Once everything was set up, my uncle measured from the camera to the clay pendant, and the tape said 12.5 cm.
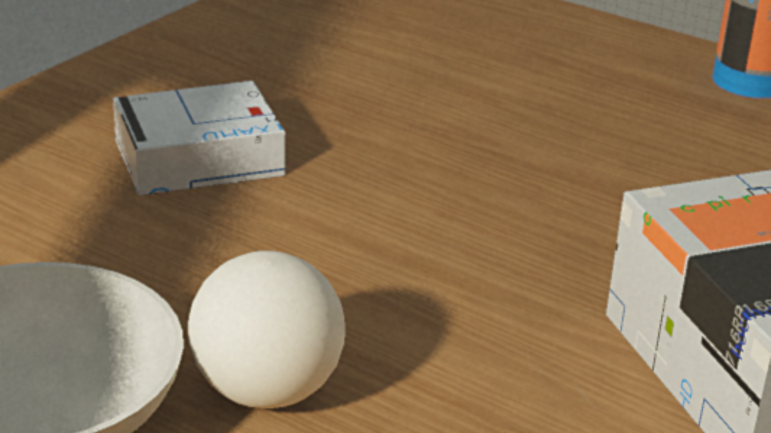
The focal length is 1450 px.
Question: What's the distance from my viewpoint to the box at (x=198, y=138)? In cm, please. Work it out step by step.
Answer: Physical size ≈ 9.0 cm
Opposite edges: (118, 147), (279, 126)
Apparent size = sqrt((279 - 118)^2 + (147 - 126)^2) = 162 px
Distance = focal length * physical size / apparent size = 1450 * 9.0 / 162 = 80.6 cm
